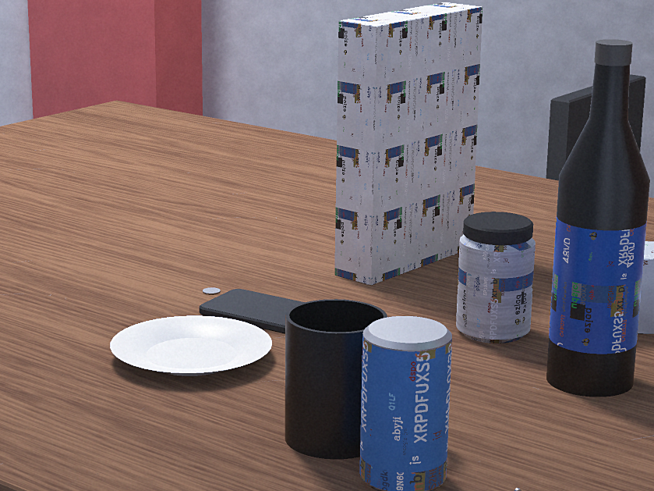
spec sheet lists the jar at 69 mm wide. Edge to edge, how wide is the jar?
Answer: 69 mm.
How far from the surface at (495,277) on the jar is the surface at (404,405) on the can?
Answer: 340 mm.
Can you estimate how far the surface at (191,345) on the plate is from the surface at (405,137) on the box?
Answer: 344 mm.
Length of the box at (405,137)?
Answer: 279 mm.
